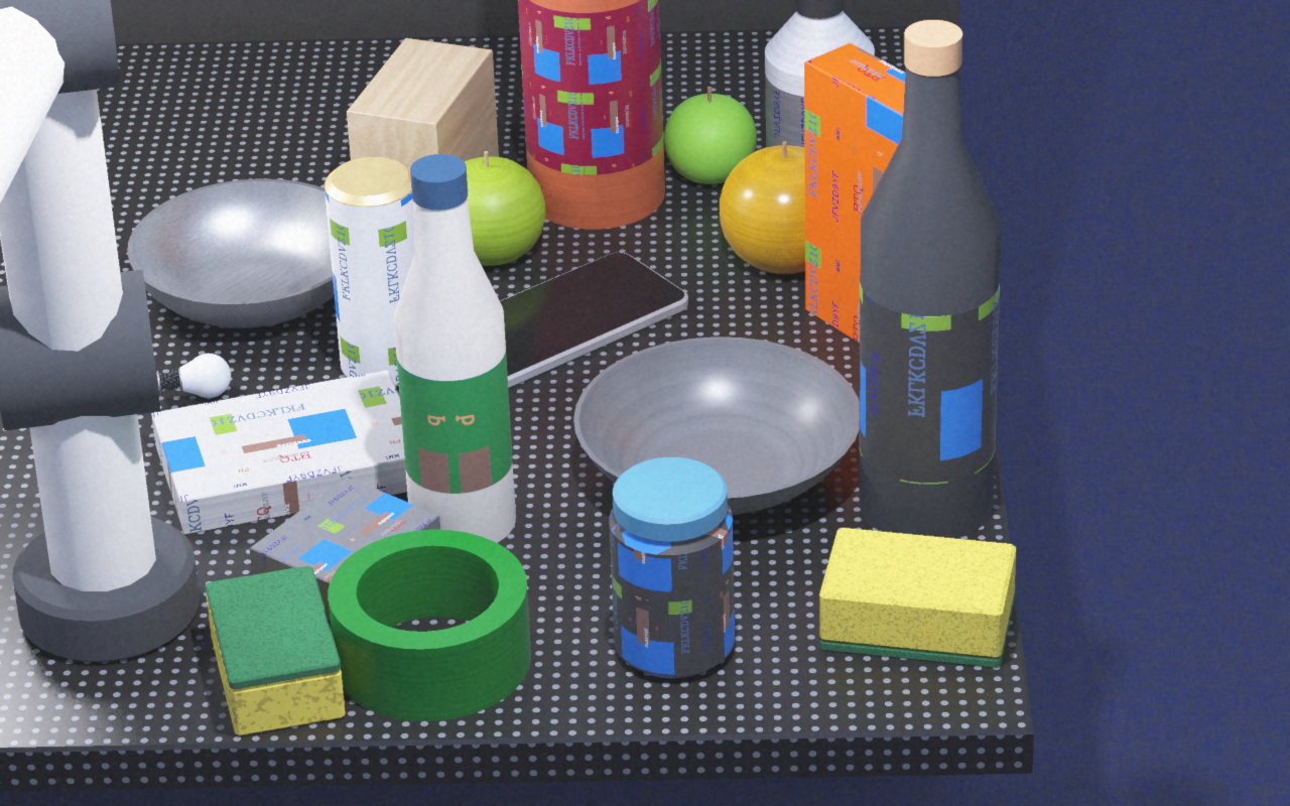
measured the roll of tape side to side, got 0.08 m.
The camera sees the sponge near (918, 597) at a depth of 1.53 m.
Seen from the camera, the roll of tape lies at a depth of 1.5 m.
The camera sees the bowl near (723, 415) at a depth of 1.68 m.
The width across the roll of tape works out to 0.08 m.
